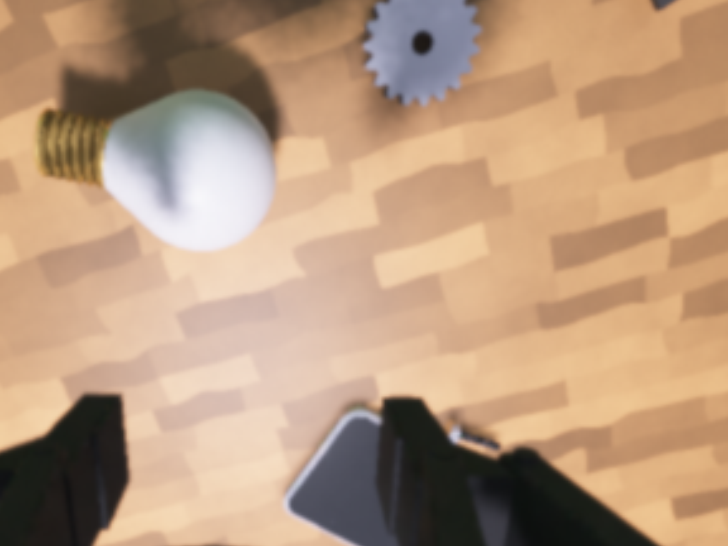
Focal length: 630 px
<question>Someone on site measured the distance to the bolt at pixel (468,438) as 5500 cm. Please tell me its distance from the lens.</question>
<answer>It looks closer to 31.5 cm, so I'd double-check that 5500 cm.</answer>
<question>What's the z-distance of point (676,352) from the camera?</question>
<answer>32.6 cm</answer>
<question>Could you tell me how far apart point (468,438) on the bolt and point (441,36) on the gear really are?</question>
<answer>18 cm</answer>
